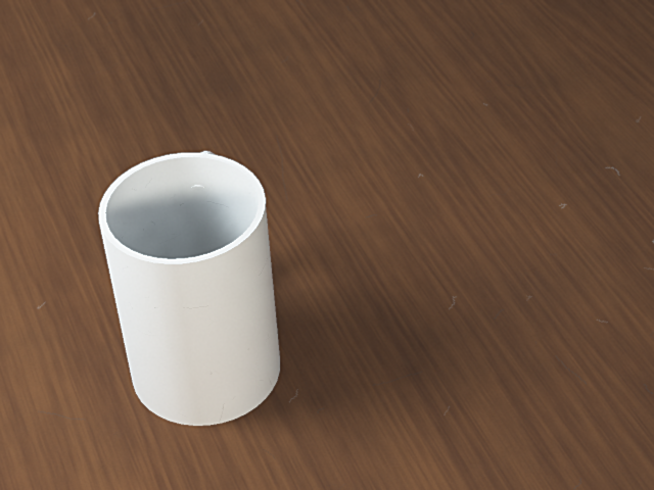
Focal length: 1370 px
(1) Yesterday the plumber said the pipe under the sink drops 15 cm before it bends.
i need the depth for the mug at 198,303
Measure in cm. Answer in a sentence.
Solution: It's roughly 61.5 cm from the lens.
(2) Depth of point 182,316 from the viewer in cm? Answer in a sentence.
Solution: Its depth is about 62 cm.
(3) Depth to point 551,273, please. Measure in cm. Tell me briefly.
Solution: Maybe 74 cm.
